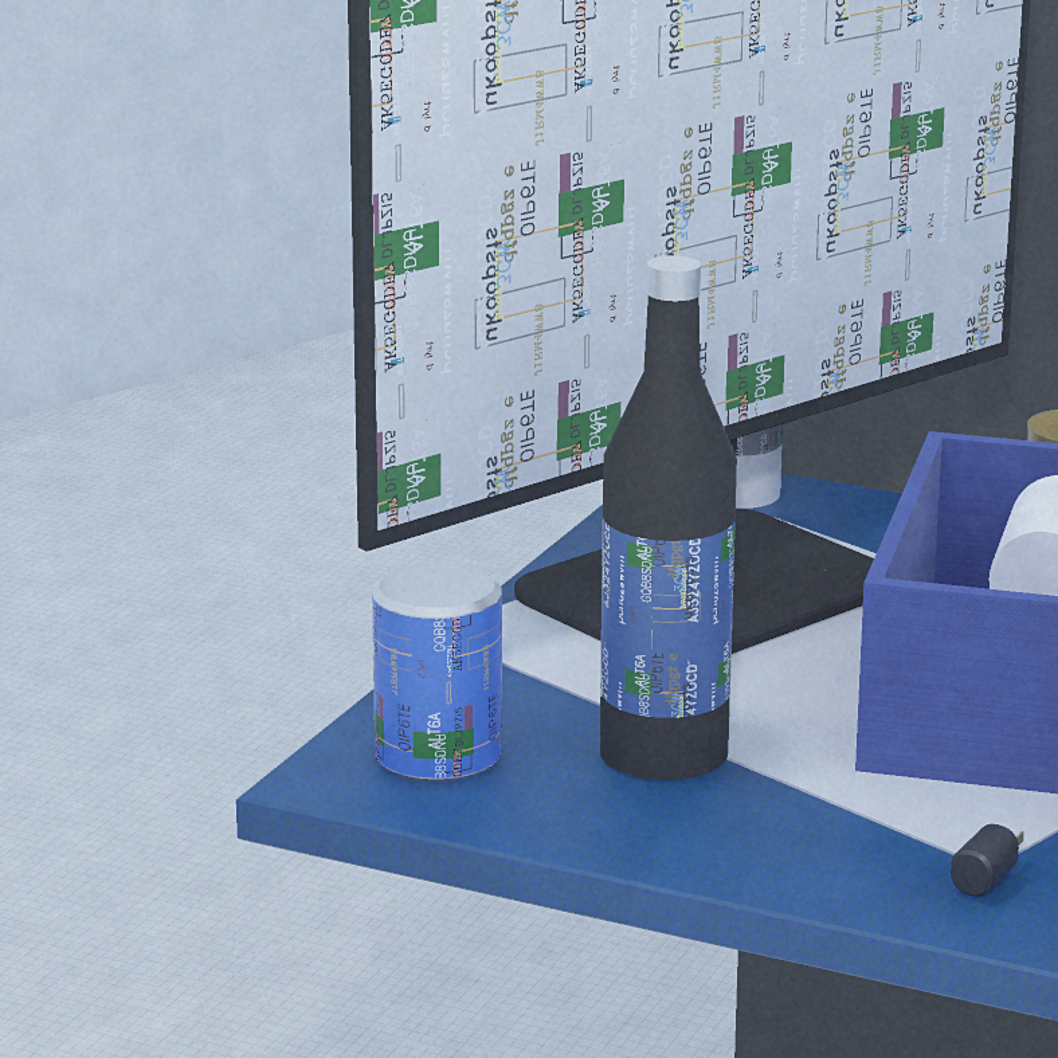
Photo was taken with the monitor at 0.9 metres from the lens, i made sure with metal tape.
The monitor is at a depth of 0.9 metres.
